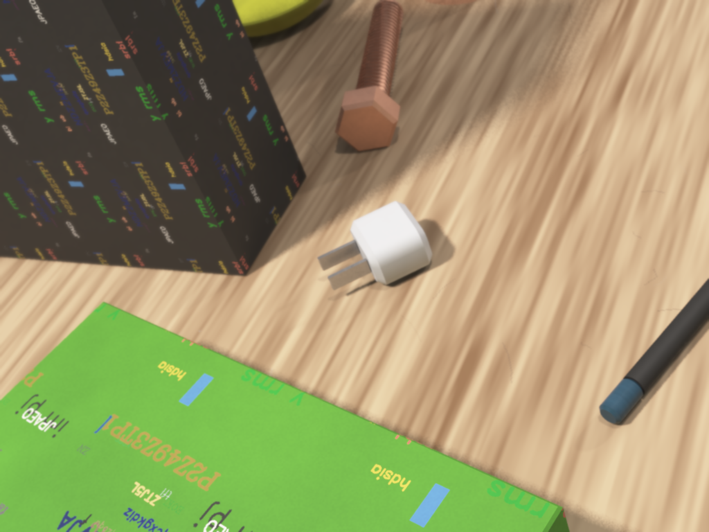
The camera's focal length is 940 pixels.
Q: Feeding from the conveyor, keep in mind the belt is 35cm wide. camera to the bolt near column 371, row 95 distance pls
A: about 40cm
